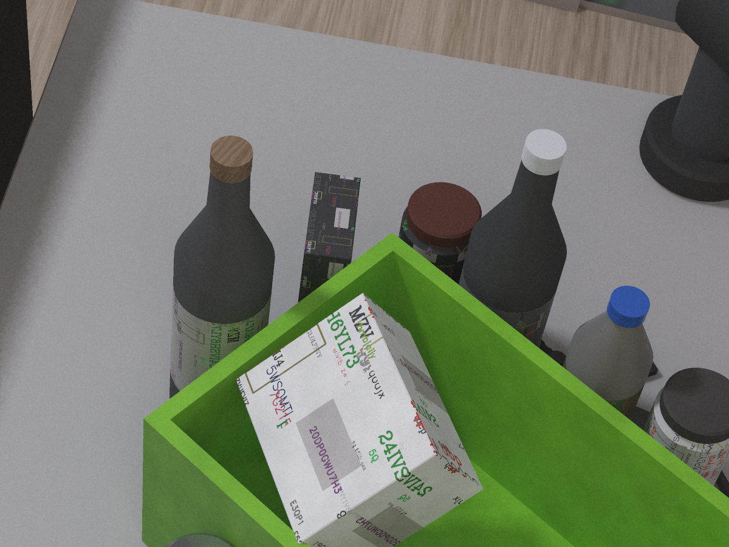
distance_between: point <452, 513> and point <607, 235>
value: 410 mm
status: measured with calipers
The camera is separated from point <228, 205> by 1469 mm.
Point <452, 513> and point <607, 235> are 410 mm apart.
